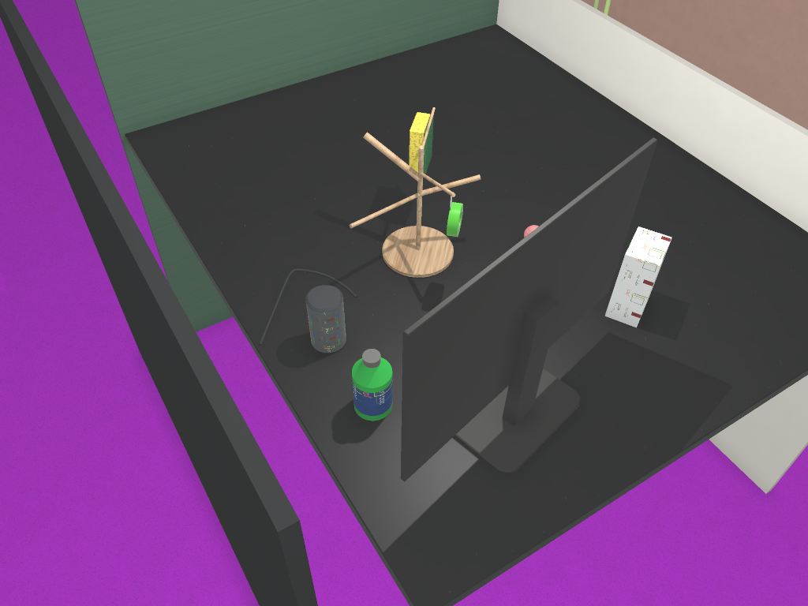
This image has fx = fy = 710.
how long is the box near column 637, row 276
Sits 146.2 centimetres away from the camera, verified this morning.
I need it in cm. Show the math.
Depth = 146.2 cm (your figure)
Edges: (619, 321), (653, 232)
Apparent span = √((653 - 619)² + (321 - 232)²) = 95 px
True span = depth · apparent span / focal length = 146.2 · 95 / 710 = 19.6 cm
